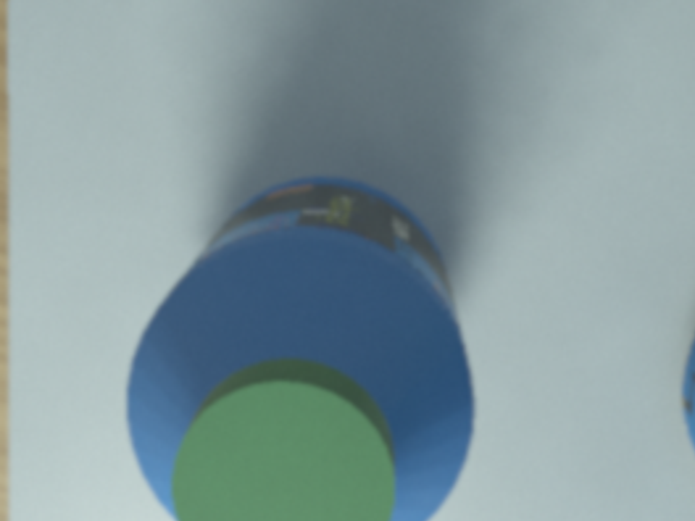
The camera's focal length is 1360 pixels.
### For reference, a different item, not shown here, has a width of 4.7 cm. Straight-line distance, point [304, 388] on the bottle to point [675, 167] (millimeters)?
Around 147 mm

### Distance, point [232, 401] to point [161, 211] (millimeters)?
Around 129 mm

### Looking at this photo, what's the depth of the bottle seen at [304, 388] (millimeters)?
Around 179 mm

